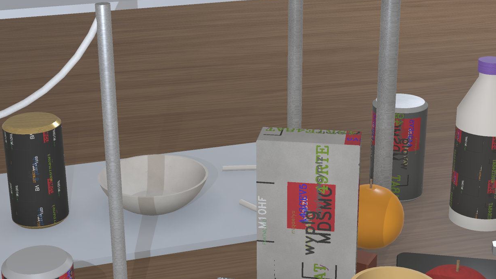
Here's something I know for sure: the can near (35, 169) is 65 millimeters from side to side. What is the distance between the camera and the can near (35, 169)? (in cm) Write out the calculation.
Real size = 6.5 cm (given)
Edge pixels: (7, 173), (65, 167)
Size in the image = sqrt((65 - 7)**2 + (173 - 167)**2) = 58 px
Focal length ~ 830 px
Distance = focal length * real size / size in the image = 830 * 6.5 / 58 = 93.0 cm
